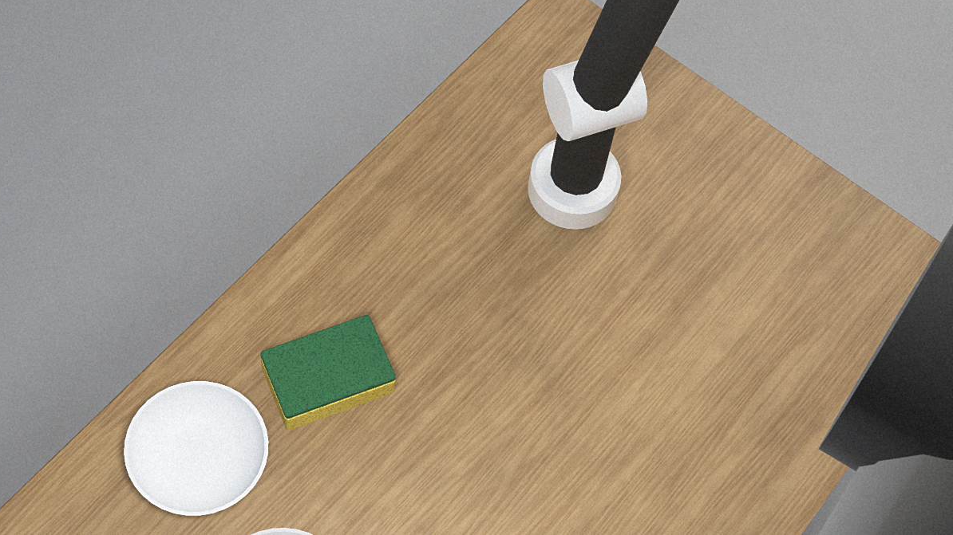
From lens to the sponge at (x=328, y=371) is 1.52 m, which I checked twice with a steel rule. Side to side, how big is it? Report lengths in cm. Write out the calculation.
Distance ≈ 152.0 cm (your figure)
Endpoints: (314, 332), (342, 410)
Apparent span = √((342 − 314)² + (410 − 332)²) = 83 px
Focal length ≈ 1770 px
Real span = distance × apparent span ÷ focal length = 152.0 × 83 ÷ 1770 = 7.1 cm
